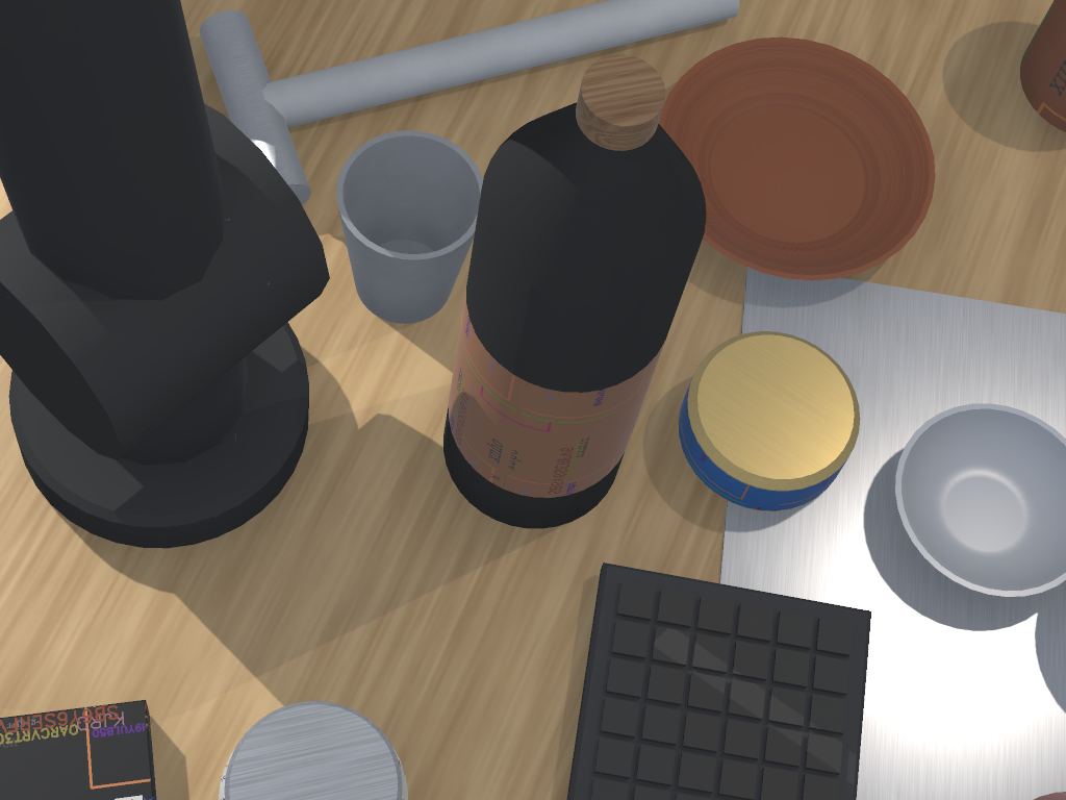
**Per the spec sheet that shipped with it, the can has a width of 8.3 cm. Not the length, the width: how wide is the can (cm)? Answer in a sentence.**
The span of the can from edge to edge is 8.3 cm.

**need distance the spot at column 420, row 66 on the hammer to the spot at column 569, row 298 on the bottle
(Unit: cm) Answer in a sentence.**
A string stretched from the spot at column 420, row 66 on the hammer to the spot at column 569, row 298 on the bottle would measure 32.5 cm.

